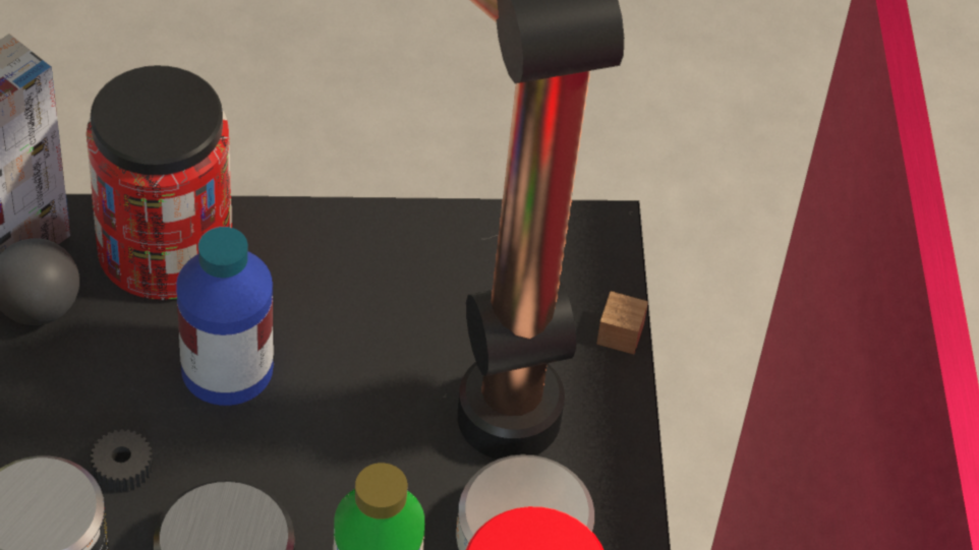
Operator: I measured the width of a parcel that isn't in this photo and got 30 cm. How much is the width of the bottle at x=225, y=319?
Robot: around 6 cm
